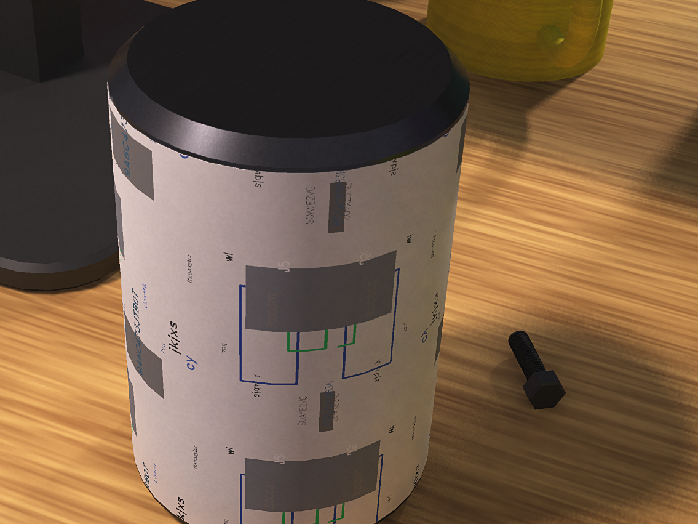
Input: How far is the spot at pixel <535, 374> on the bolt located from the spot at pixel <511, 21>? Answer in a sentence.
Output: As the crow flies, the spot at pixel <535, 374> on the bolt to the spot at pixel <511, 21> is 18.6cm.
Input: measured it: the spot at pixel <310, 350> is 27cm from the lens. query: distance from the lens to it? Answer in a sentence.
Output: In camera coordinates, the spot at pixel <310, 350> has a depth of 27cm.
